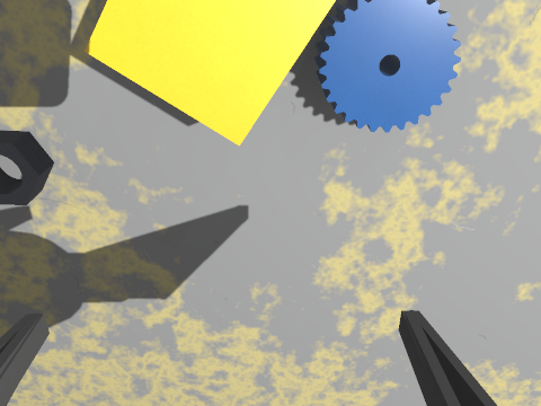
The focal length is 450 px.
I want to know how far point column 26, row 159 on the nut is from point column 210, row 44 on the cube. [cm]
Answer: 9.5
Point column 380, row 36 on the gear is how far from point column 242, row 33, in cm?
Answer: 4.9
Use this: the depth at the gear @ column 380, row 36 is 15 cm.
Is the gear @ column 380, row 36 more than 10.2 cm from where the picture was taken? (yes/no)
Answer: yes
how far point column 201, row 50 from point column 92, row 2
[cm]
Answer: 6.9
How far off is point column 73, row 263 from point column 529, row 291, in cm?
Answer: 22.5
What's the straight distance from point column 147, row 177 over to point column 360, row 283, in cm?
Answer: 11.4
